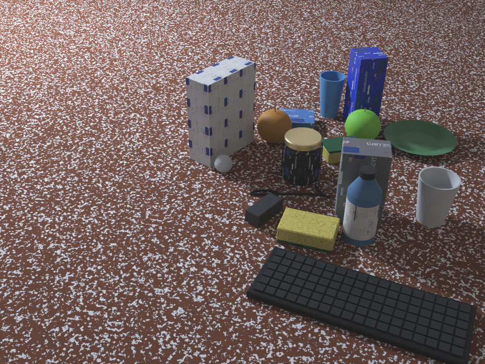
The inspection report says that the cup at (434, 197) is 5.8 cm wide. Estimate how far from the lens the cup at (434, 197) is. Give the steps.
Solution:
Actual size ≈ 5.8 cm (from the question)
Endpoints: (418, 189), (451, 204)
Apparent size = √((451 − 418)² + (204 − 189)²) = 36 px
Focal length ≈ 590 px
Distance = focal length × actual size / apparent size = 590 × 5.8 / 36 = 95.1 cm
